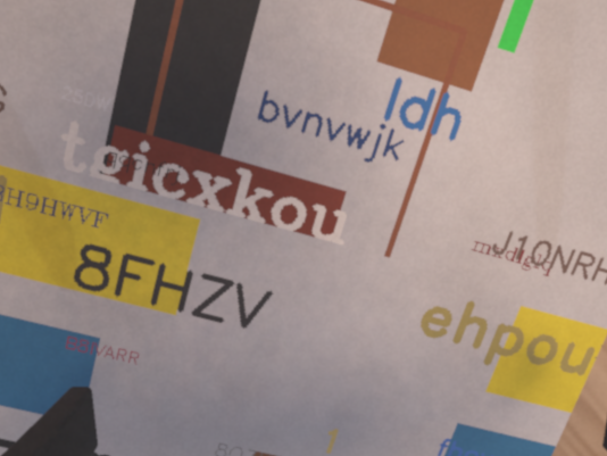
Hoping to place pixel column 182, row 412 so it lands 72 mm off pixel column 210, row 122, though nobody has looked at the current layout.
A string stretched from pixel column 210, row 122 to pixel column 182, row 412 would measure 71 mm.
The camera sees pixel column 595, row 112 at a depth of 102 mm.
